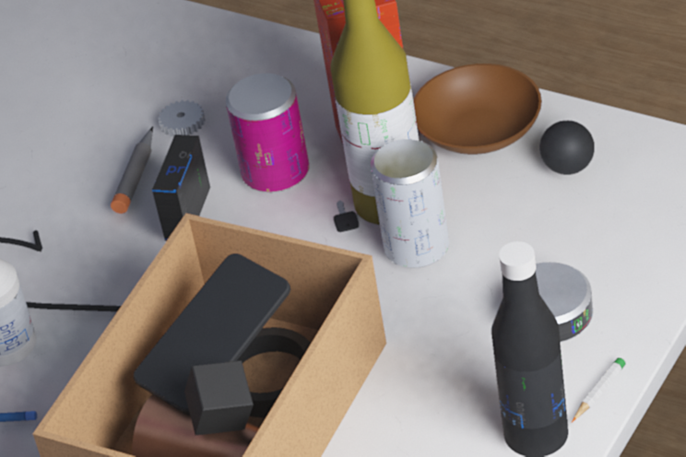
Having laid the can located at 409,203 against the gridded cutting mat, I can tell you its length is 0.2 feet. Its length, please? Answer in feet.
0.2 feet.
